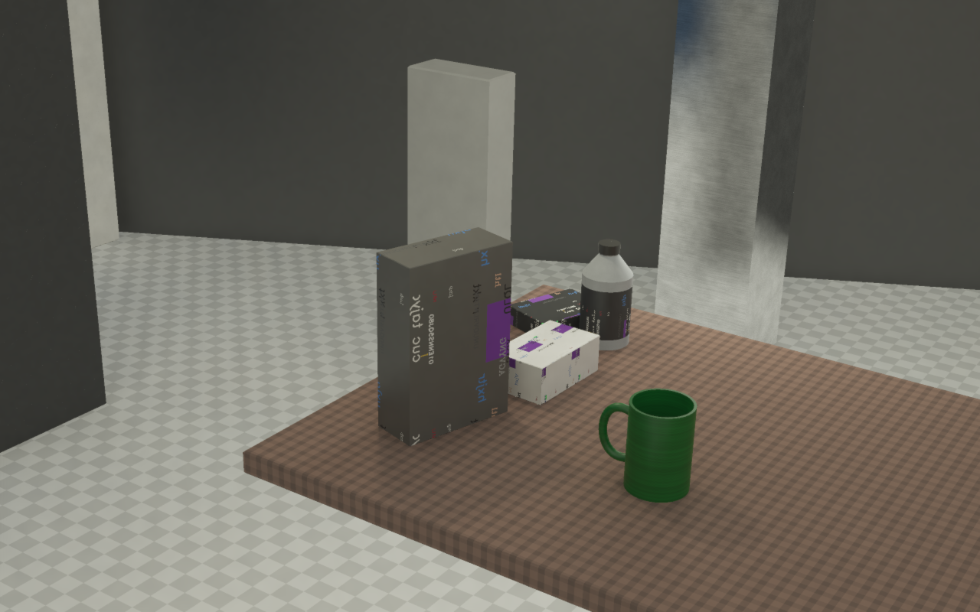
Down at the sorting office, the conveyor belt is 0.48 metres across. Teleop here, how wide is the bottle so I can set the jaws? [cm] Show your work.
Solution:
Depth: about 180.7 cm
Opposite edges: (581, 293), (631, 296)
Apparent span = sqrt((631 - 581)^2 + (296 - 293)^2) = 50 px
Focal length: about 1330 px
Real span = depth * apparent span / focal length = 180.7 * 50 / 1330 = 6.8 cm
